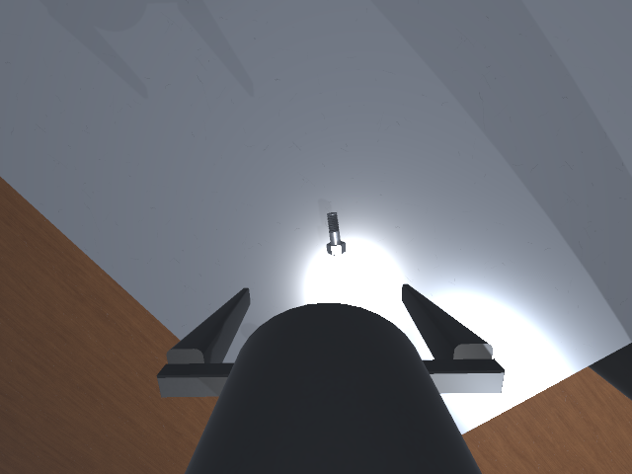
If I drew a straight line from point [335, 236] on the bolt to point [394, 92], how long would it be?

Measured point to point, point [335, 236] on the bolt and point [394, 92] are 13.1 centimeters apart.

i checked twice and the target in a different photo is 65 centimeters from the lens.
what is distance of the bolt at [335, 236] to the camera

The distance from the camera to the bolt at [335, 236] is 24.3 centimeters.

